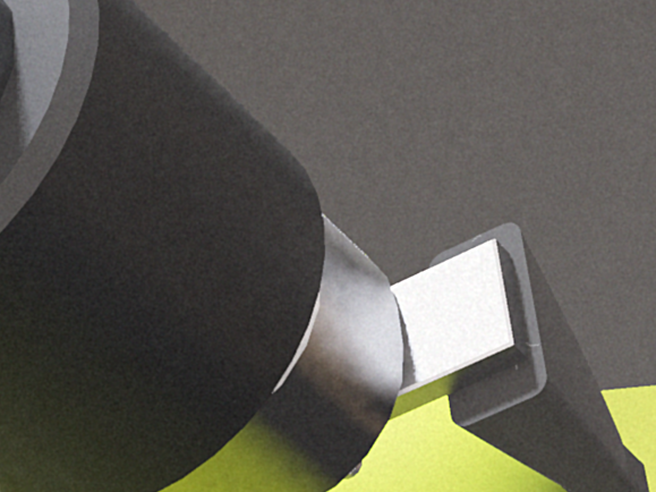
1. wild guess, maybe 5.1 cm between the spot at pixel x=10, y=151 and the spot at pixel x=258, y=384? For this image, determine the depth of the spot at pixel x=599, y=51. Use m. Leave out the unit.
2.124
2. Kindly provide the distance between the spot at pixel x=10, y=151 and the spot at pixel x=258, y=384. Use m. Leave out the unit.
0.06
